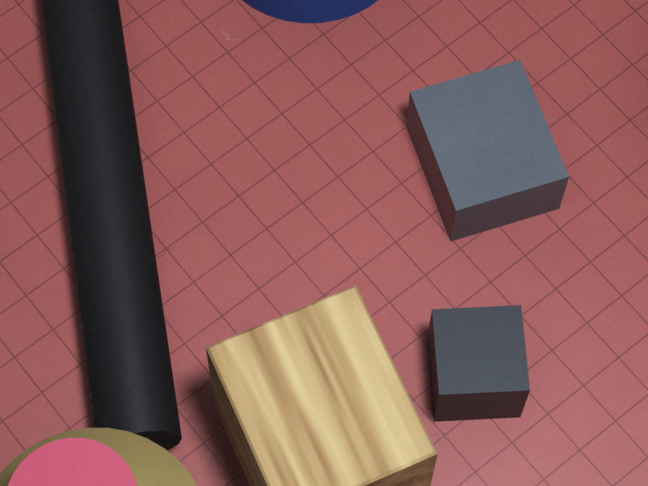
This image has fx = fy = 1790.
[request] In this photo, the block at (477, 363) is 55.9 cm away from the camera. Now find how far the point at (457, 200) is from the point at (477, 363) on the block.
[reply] It comes to 5.7 cm.
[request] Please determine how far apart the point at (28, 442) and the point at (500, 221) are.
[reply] 17.2 cm
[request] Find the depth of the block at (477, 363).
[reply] Based on your figure, 55.9 cm.
